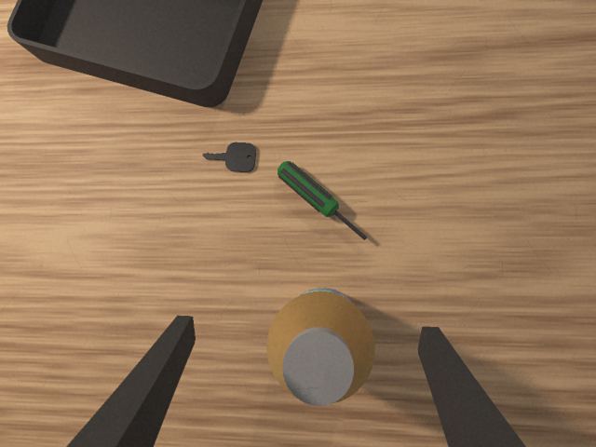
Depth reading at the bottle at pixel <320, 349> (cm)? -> 15.2
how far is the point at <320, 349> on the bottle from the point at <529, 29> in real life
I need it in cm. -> 34.7
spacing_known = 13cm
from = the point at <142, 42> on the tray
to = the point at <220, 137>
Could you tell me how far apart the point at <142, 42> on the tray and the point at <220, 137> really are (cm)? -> 13
